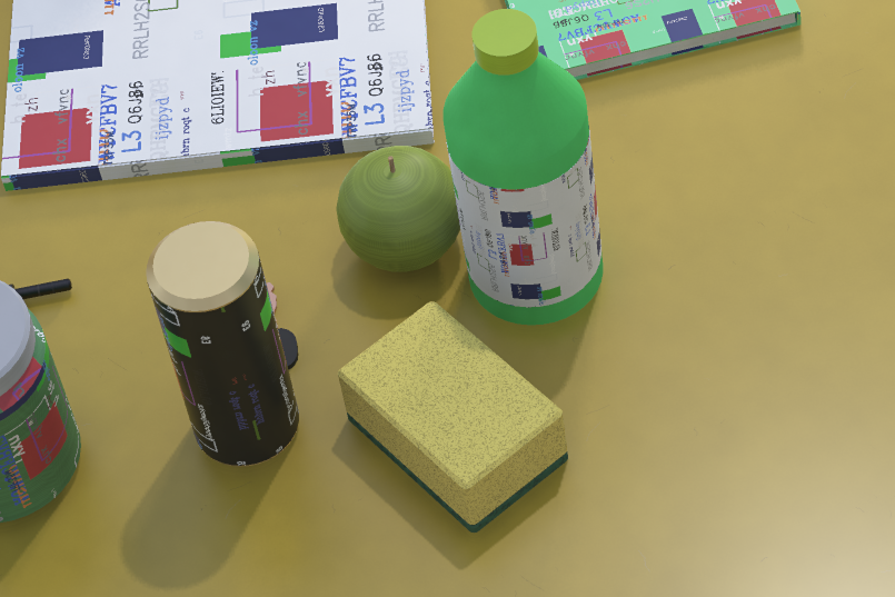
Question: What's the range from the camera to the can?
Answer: 1.26 metres

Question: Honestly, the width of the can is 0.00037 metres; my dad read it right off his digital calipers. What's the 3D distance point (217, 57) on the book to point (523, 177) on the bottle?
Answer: 0.28 metres

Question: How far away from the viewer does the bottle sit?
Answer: 1.29 metres

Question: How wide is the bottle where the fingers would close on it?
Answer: 0.07 metres

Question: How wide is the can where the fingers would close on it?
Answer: It looks closer to 0.05 metres, so I'd double-check that 0.00037 metres.

